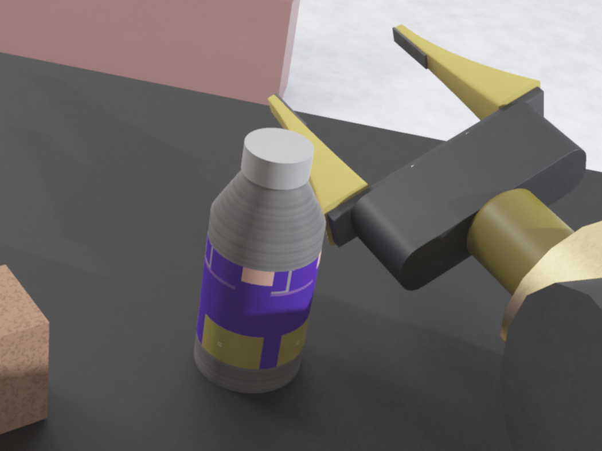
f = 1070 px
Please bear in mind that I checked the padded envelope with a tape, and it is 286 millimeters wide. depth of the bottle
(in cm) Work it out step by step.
Physical span ≈ 5.0 cm
Endpoints: (205, 253), (318, 267)
Apparent span = √((318 - 205)² + (267 - 253)²) = 114 px
Distance from the camera = focal length × physical span / apparent span = 1070 × 5.0 / 114 = 46.9 cm
